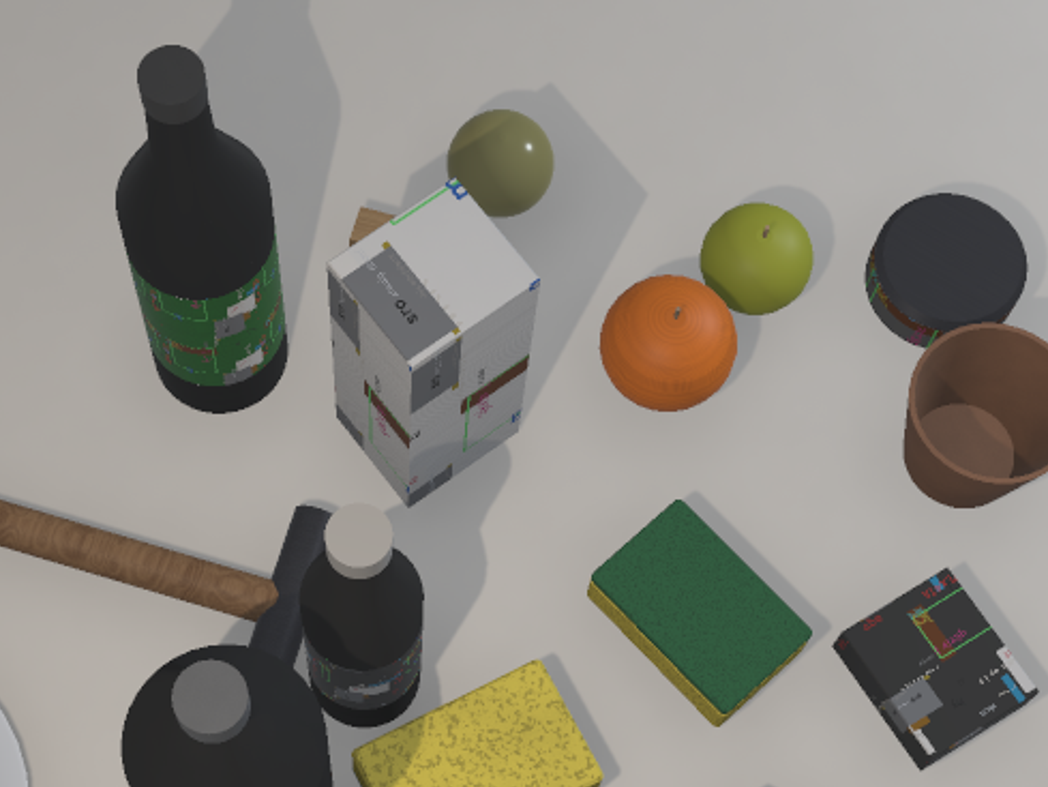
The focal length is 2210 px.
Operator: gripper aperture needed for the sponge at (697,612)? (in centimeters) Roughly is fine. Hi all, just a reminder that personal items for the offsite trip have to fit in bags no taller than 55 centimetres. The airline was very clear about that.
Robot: 7 centimetres, roughly.
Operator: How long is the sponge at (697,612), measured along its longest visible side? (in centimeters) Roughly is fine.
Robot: Roughly 10 centimetres.
